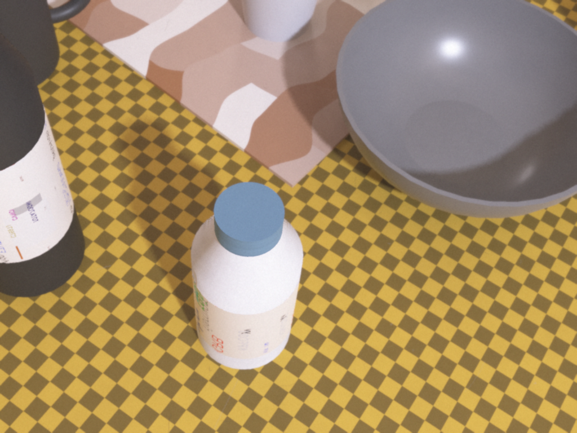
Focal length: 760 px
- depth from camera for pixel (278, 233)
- approx. 320 millimetres
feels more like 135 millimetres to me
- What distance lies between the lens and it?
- approx. 320 millimetres
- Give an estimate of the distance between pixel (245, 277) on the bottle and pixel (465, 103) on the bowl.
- approx. 248 millimetres
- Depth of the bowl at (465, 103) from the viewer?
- approx. 509 millimetres
